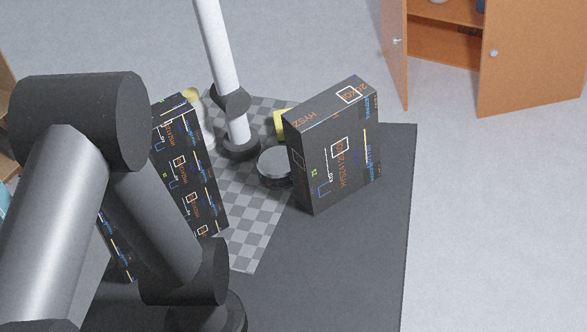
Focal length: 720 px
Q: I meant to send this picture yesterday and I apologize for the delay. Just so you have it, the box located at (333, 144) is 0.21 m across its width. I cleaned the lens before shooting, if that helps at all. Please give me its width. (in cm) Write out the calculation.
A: Physical span ≈ 21.0 cm (from the question)
Answer: 21.0 cm
